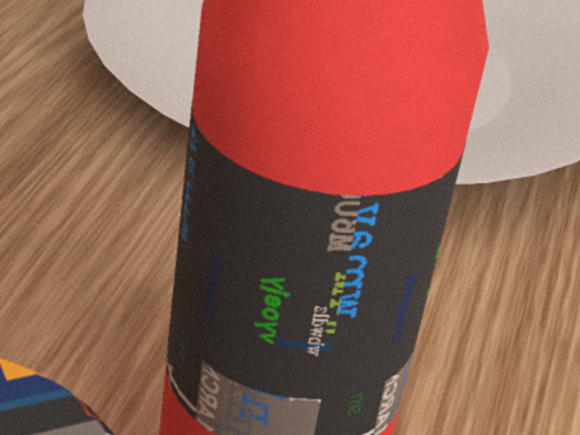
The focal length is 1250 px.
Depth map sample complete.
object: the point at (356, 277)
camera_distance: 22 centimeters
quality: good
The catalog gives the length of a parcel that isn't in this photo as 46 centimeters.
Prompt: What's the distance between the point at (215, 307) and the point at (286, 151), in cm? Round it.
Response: 4 centimeters

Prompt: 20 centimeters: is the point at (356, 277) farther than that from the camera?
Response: Yep

